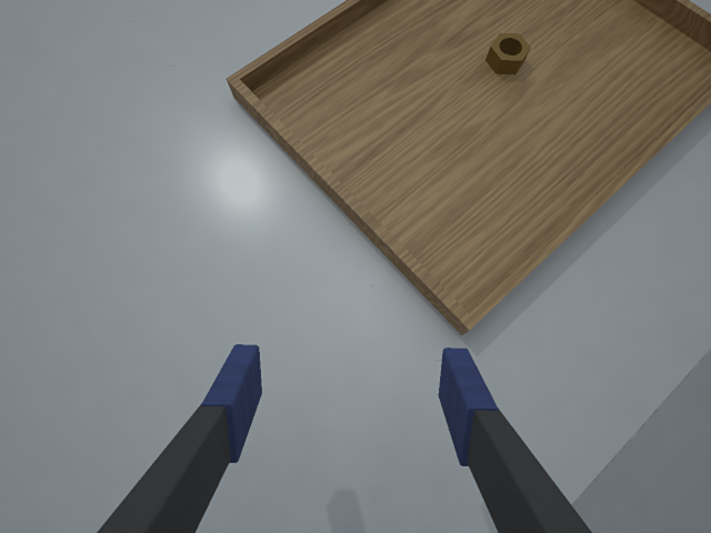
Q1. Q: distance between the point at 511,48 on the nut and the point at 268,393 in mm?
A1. 303 millimeters

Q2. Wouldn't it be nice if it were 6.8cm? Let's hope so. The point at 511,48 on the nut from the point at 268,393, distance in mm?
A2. 303 millimeters

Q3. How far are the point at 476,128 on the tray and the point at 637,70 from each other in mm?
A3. 136 millimeters

